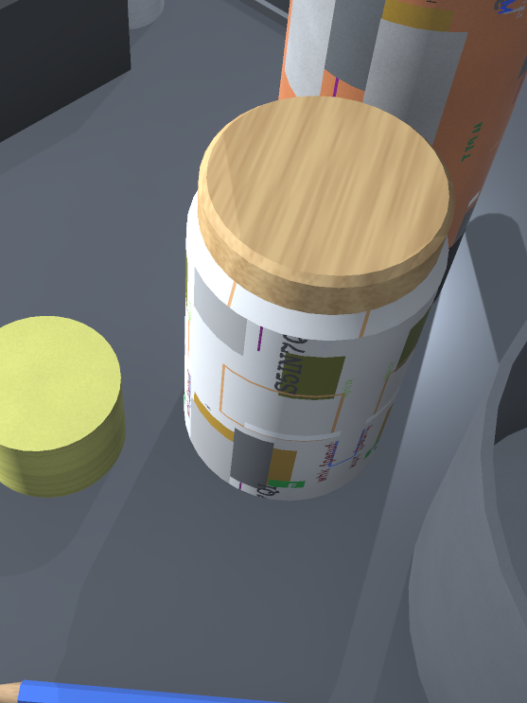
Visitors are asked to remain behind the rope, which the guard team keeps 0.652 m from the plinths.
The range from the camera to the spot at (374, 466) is 0.328 m.
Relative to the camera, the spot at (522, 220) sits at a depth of 0.398 m.
